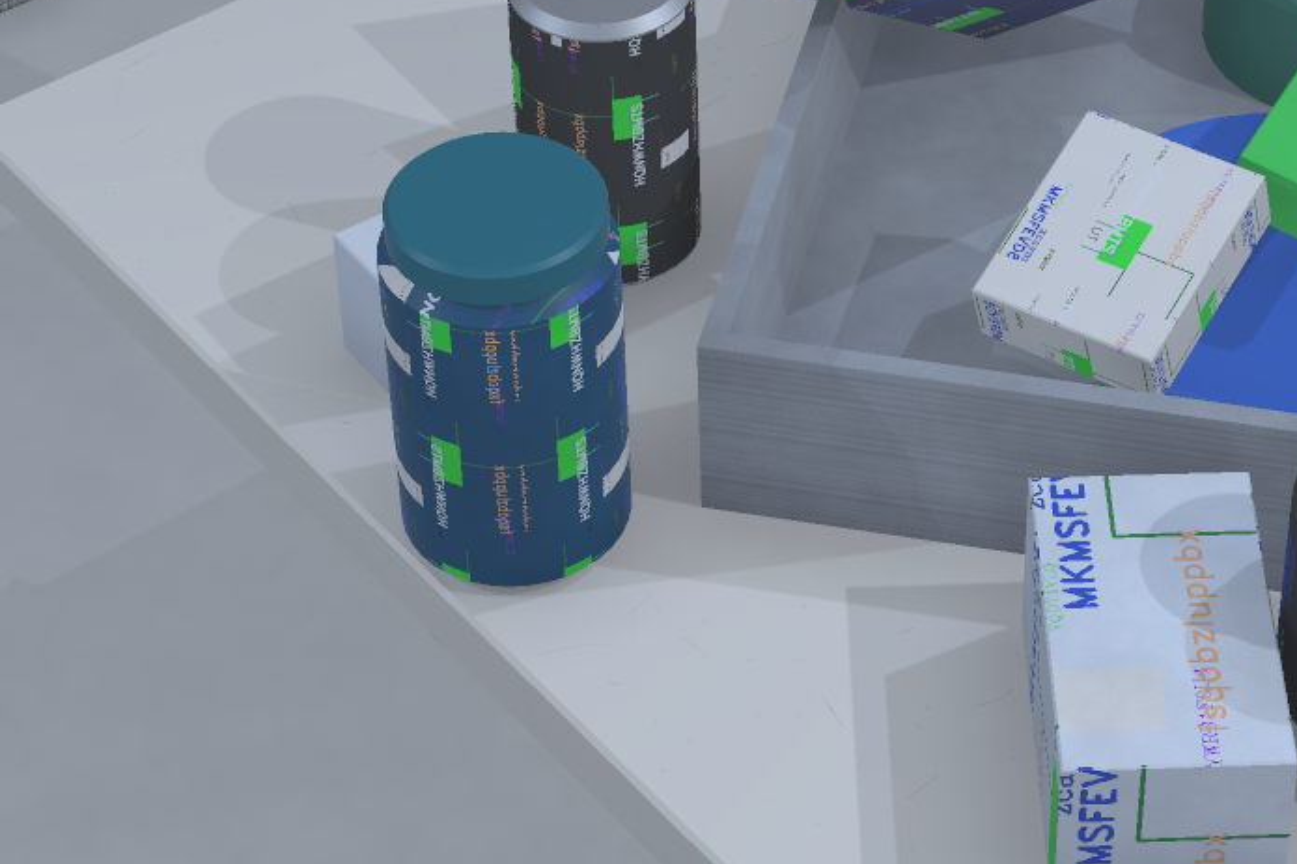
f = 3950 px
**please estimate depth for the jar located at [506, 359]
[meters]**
The depth is 1.25 m.

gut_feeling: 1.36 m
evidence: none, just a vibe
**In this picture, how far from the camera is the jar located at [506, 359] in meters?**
1.25 m.

